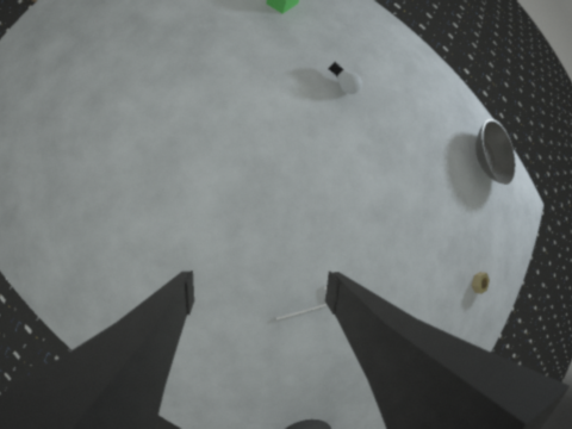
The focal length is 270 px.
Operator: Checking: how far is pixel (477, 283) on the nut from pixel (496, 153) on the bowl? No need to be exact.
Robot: Looks like 25 centimetres.
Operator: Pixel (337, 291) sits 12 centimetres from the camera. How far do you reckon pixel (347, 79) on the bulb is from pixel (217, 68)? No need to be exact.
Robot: It comes to 16 centimetres.
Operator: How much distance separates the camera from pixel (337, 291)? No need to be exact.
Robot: From what you told me, 12 centimetres.
